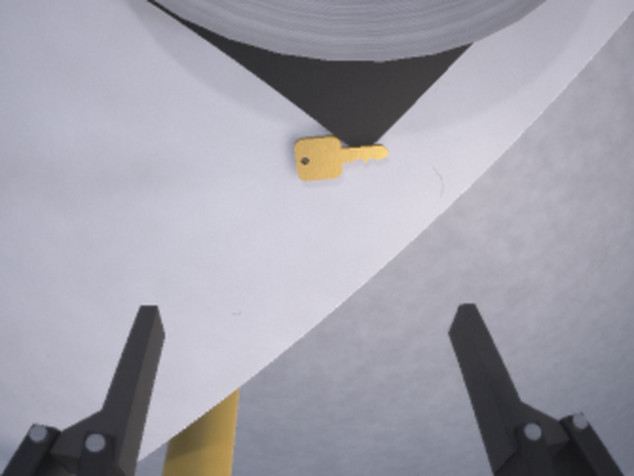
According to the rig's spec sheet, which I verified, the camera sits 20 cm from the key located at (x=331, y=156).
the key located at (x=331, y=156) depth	20 cm
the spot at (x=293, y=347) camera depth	141 cm
